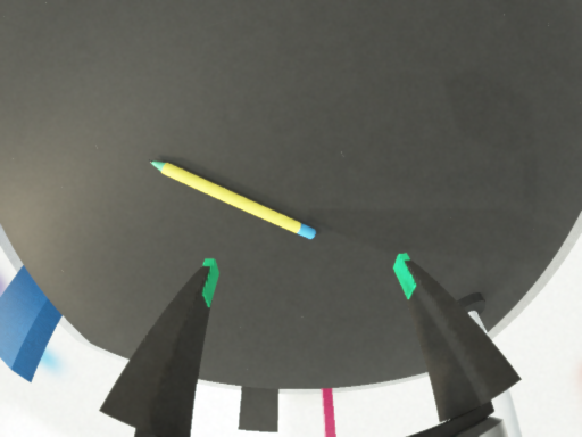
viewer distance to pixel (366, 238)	0.192 m
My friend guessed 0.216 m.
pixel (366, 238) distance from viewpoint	0.192 m
